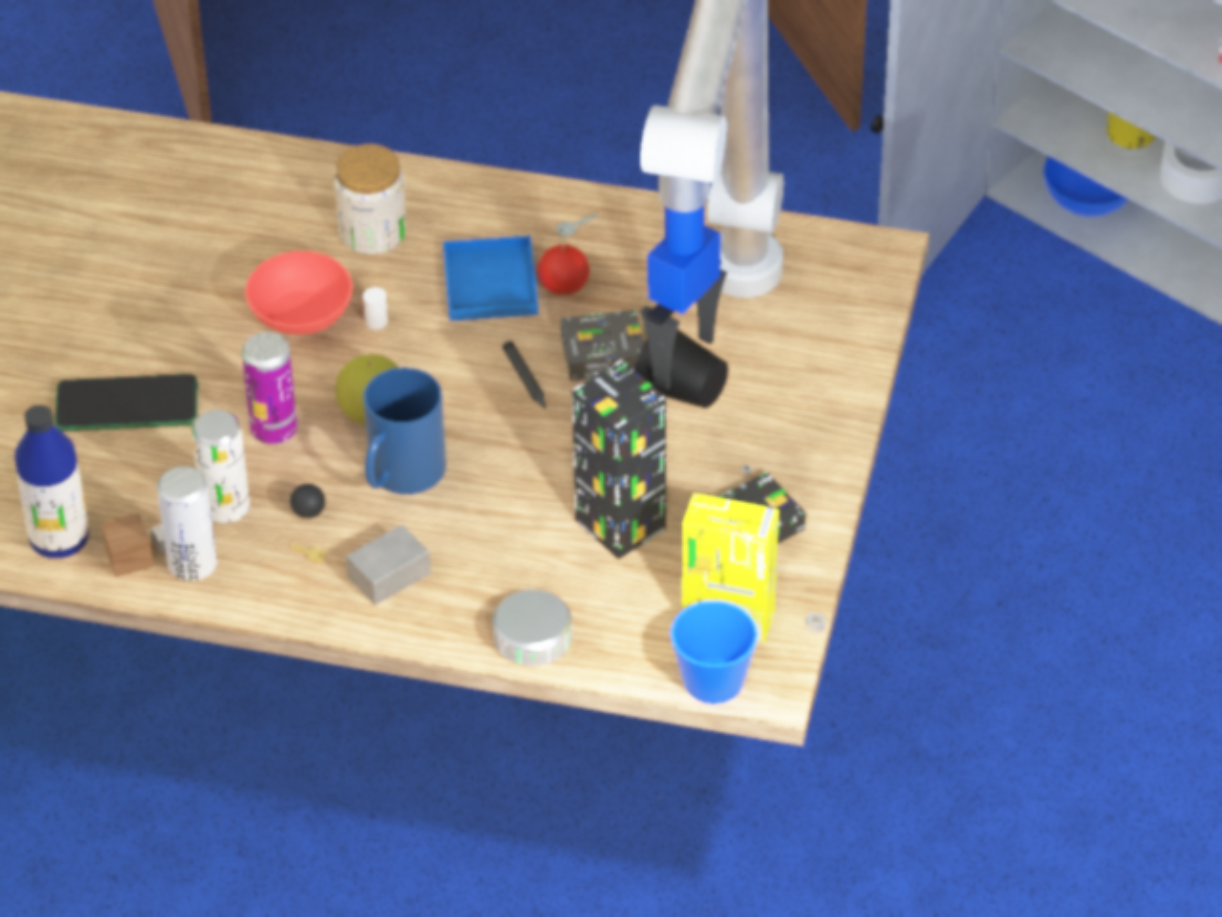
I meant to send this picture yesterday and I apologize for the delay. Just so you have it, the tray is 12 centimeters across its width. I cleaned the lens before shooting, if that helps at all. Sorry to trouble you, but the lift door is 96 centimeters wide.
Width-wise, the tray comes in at 12 centimeters.
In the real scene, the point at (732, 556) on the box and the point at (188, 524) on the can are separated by 70 centimeters, point to point.
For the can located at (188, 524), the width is 6 centimeters.
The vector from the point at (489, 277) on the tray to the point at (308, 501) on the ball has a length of 51 centimeters.
